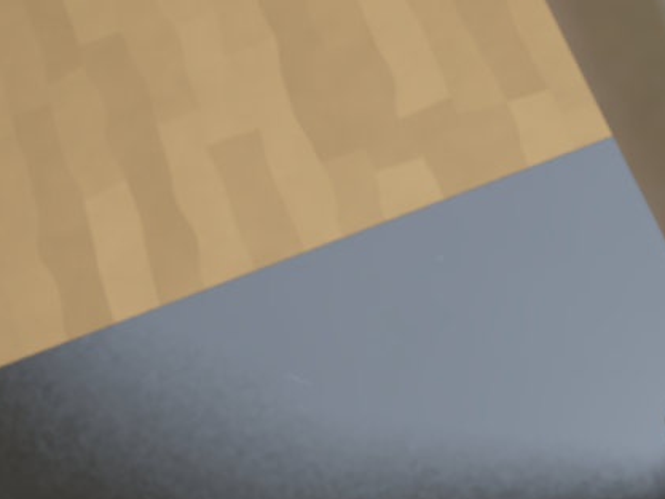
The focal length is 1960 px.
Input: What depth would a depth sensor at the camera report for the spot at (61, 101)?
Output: 206.1 cm
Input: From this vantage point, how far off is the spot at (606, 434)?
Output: 83 cm
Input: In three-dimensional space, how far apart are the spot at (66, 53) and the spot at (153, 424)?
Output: 126.6 cm
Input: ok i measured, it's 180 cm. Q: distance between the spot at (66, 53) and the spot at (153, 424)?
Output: 180 cm
